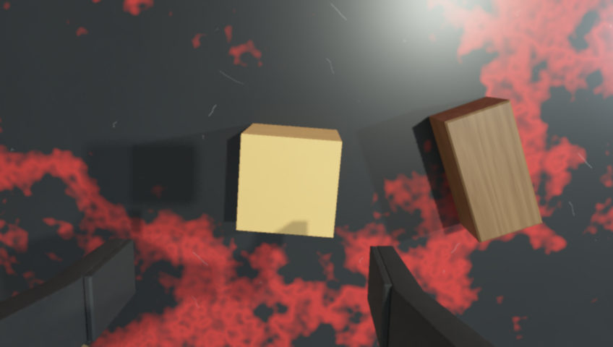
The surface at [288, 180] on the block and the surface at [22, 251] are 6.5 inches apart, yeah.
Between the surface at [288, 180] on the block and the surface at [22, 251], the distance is 6.5 inches.
